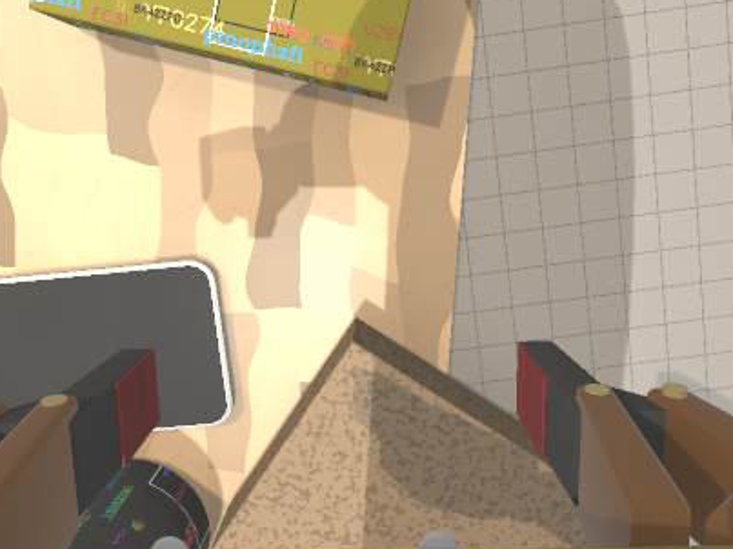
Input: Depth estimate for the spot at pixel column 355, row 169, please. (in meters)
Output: 0.278 m
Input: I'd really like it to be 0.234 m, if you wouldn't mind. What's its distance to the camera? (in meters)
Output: 0.278 m
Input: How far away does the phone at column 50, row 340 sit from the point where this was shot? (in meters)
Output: 0.286 m
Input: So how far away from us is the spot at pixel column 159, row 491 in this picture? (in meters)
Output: 0.283 m
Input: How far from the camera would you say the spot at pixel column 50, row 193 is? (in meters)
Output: 0.282 m
